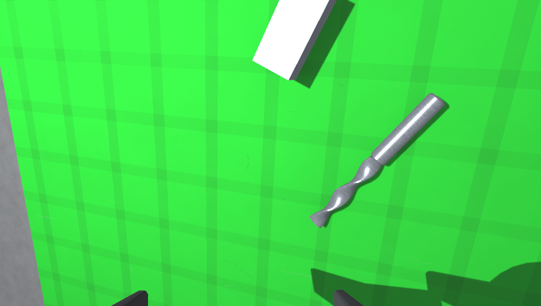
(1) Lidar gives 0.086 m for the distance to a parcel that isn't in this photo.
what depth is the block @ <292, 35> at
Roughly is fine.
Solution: The distance from the camera to the block @ <292, 35> is 0.18 m.
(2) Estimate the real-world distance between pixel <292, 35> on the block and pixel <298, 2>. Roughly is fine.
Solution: The vector from pixel <292, 35> on the block to pixel <298, 2> has a length of 0.02 m.
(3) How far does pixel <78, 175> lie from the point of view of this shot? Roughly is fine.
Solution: Pixel <78, 175> has a depth from the camera of 0.28 m.
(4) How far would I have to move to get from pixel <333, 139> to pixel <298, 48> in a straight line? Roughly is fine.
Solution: Measured in 3D, the distance from pixel <333, 139> to pixel <298, 48> is 0.07 m.
